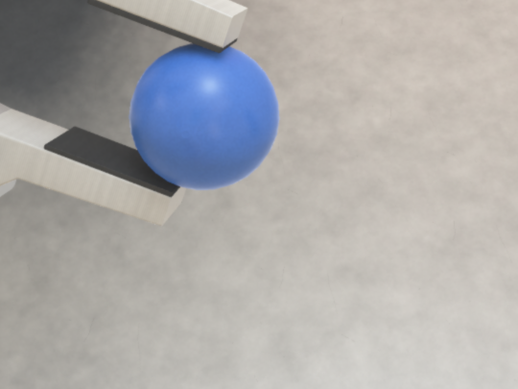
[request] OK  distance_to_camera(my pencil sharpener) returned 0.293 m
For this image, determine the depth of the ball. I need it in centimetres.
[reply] 20.6
